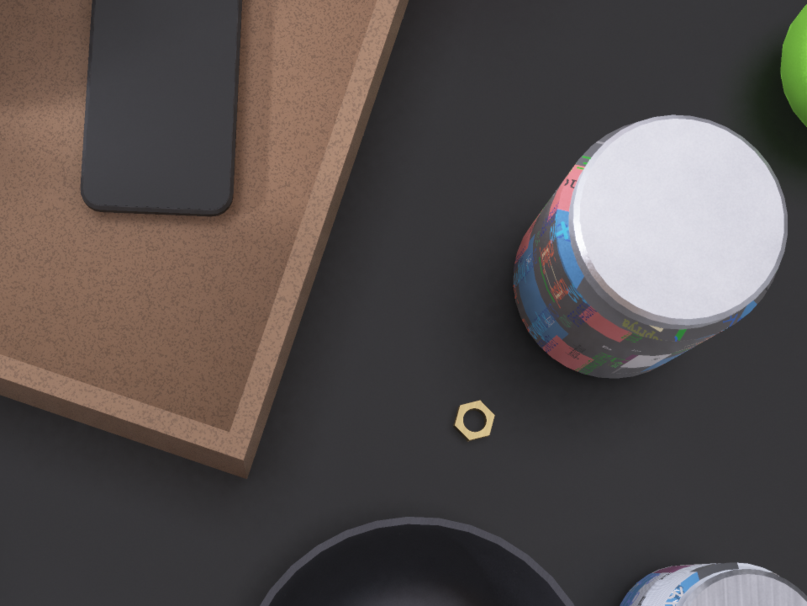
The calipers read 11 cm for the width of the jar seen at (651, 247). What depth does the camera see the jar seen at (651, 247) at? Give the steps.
True size: about 11.0 cm (given)
Edges: (591, 146), (701, 341)
Size in the image = sqrt((701 - 591)^2 + (341 - 146)^2) = 224 px
Focal length: about 1760 px
Depth = focal length * true size / size in the image = 1760 * 11.0 / 224 = 86.4 cm
